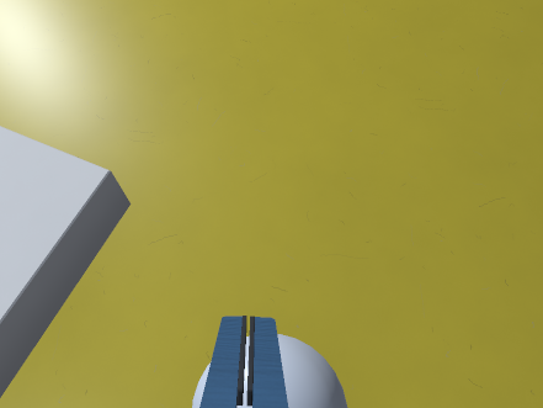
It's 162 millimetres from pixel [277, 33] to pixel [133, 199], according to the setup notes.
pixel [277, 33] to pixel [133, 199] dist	162 millimetres
